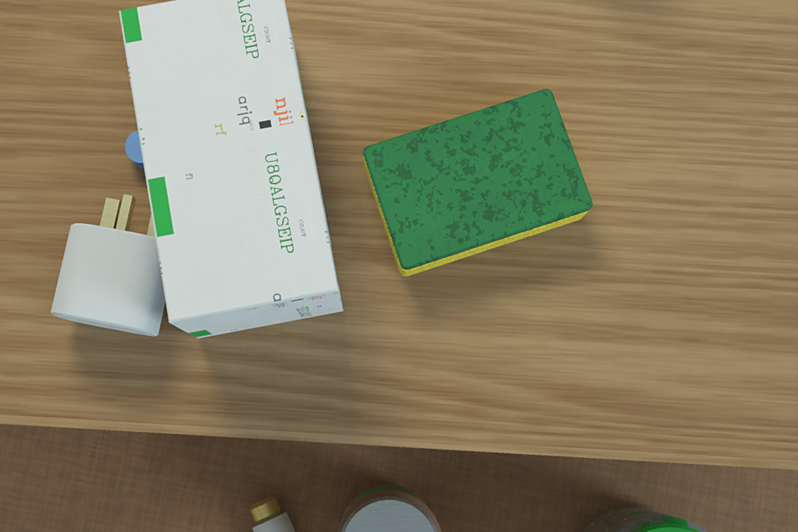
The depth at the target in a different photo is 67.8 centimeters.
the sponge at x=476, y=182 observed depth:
54.8 centimeters
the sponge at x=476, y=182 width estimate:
6.1 centimeters
